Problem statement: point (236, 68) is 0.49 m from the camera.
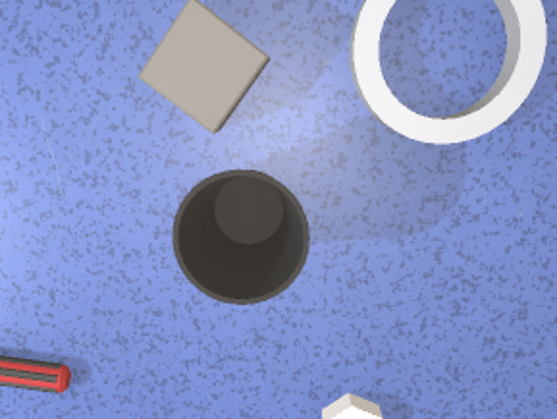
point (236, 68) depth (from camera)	0.49 m.
